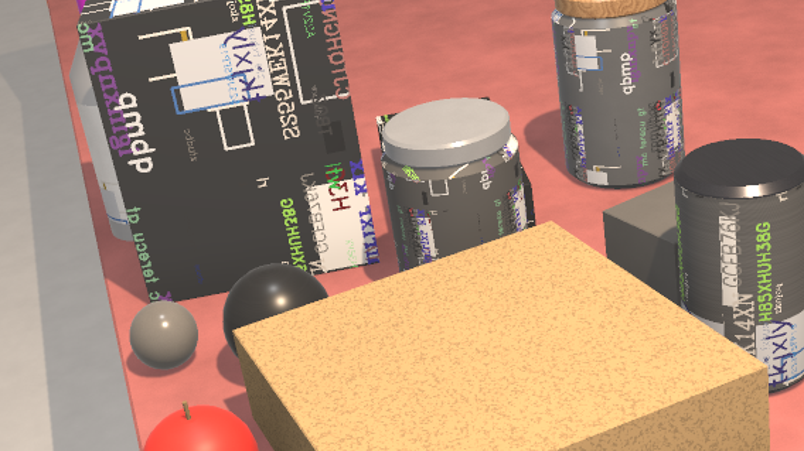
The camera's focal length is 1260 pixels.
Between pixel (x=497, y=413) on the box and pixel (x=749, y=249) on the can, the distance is 0.15 meters.
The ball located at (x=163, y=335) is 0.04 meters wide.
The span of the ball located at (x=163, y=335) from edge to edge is 0.04 meters.
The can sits 0.6 meters from the camera.
